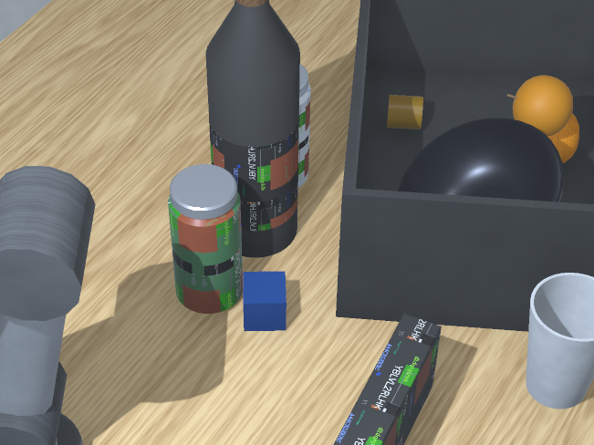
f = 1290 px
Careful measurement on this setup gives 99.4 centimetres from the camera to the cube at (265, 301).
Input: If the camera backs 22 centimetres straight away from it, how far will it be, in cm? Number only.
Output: 121.4
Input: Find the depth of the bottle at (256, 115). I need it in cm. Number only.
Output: 96.2
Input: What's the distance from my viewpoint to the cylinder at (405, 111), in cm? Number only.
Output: 116.3
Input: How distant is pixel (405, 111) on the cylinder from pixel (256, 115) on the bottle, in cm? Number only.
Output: 23.8
